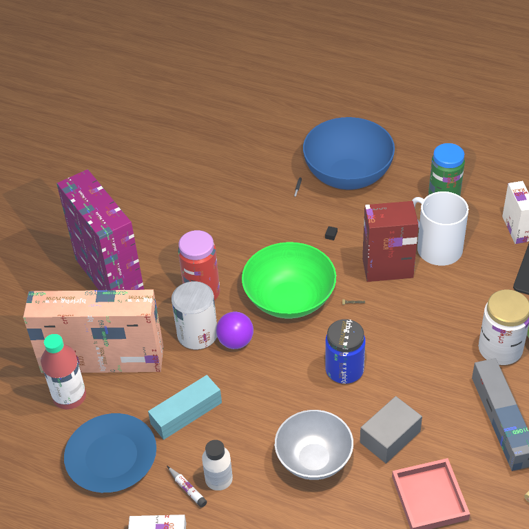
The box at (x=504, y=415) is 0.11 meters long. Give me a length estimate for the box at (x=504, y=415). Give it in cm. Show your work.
True size = 11.0 cm (from the question)
There's nothing to calculate: the length is 11.0 cm.
